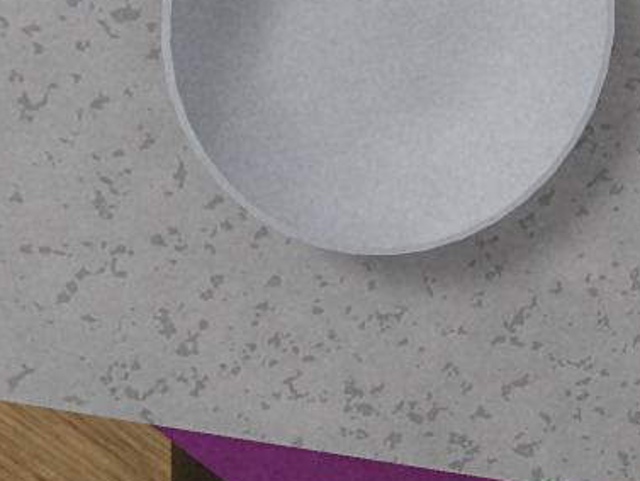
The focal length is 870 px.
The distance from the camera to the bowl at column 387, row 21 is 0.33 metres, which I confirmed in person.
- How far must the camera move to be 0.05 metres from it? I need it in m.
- 0.28 metres
